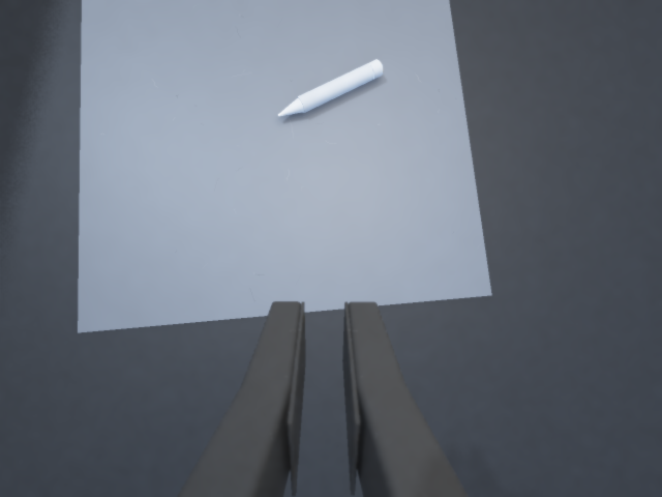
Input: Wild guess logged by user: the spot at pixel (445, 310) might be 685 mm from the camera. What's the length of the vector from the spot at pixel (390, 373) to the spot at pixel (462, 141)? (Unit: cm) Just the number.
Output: 38.7
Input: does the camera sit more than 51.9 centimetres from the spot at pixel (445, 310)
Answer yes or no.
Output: no
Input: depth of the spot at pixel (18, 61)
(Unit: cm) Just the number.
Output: 36.1
